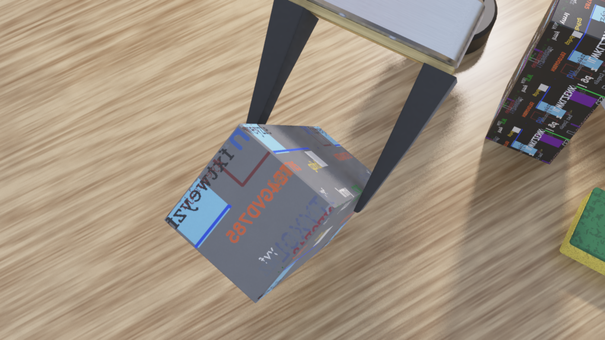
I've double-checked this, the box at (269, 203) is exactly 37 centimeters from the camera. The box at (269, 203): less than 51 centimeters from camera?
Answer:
yes
